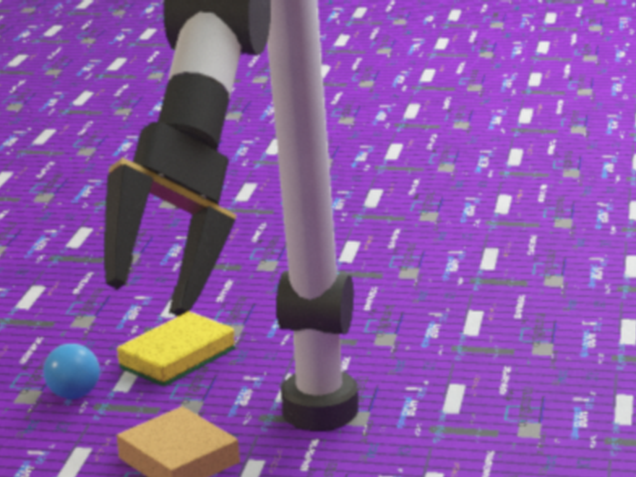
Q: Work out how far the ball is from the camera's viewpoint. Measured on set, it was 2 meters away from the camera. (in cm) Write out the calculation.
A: Depth: about 200.0 cm (your figure)
There's nothing to calculate: the depth is 200.0 cm.
